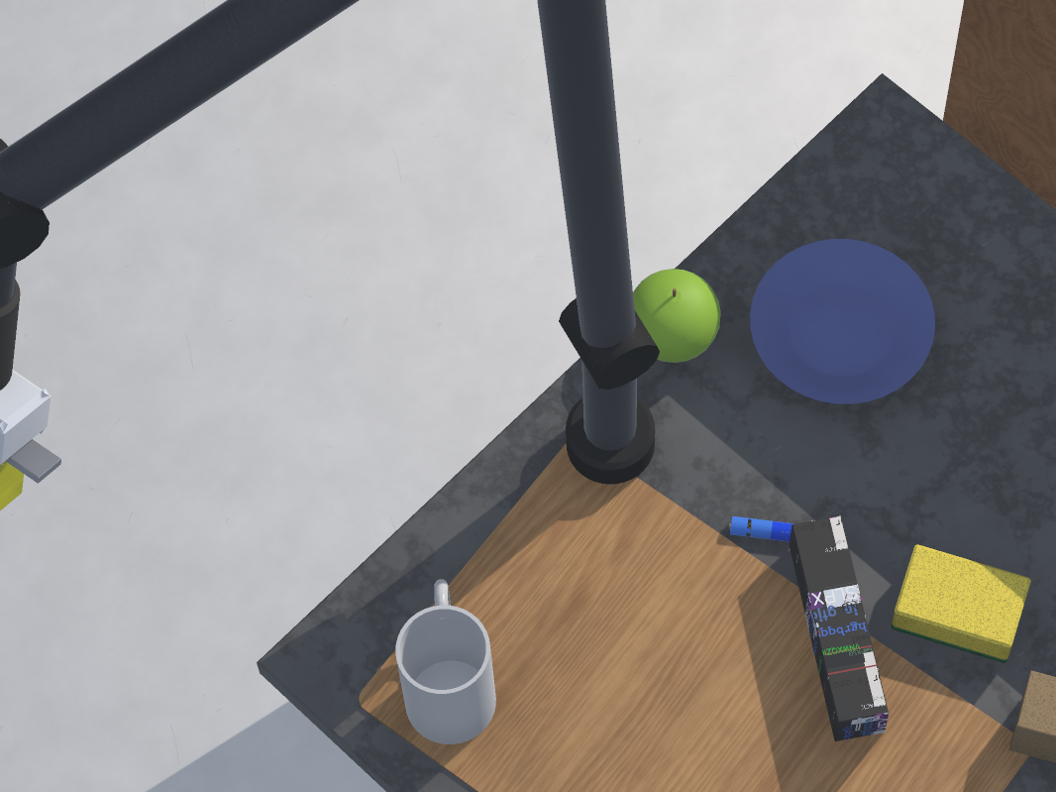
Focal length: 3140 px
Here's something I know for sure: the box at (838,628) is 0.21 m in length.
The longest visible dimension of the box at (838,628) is 0.21 m.
